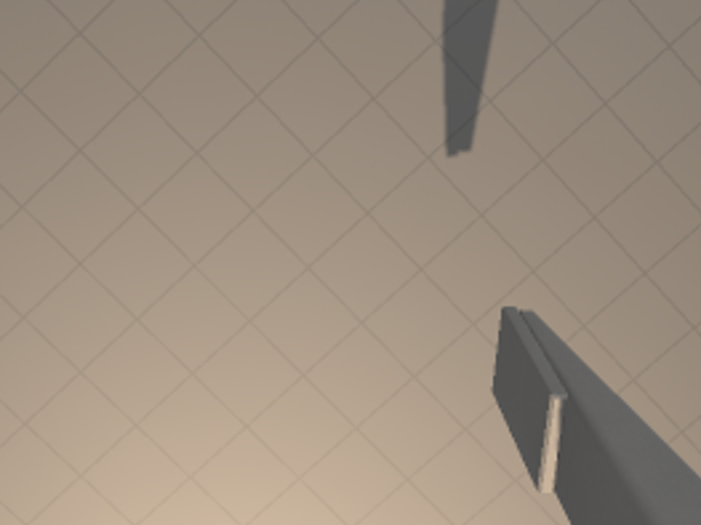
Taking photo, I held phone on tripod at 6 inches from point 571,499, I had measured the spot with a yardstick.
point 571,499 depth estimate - 6 inches
